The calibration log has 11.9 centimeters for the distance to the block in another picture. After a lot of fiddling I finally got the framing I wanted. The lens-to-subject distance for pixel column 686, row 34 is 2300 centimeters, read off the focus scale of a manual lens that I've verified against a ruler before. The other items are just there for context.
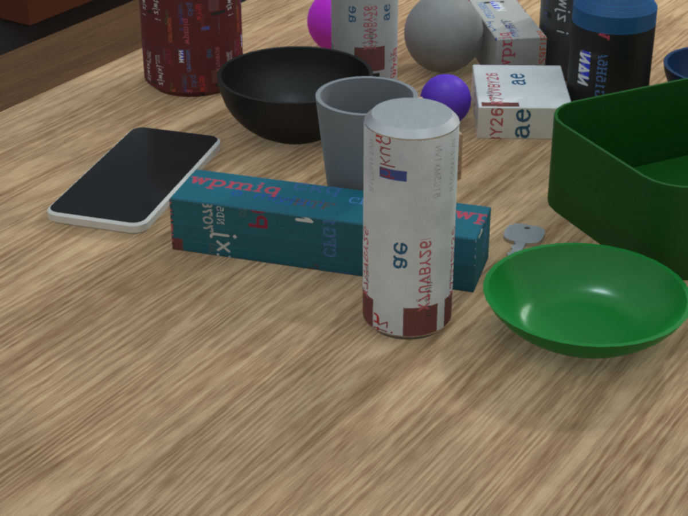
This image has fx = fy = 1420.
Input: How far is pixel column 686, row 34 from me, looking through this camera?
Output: 2300 centimeters can't be right. It looks like about 128.8 centimeters.
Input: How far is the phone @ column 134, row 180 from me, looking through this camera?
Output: 100 centimeters
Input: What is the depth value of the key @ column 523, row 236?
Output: 93.8 centimeters
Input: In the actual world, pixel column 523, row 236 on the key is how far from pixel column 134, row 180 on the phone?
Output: 27.7 centimeters
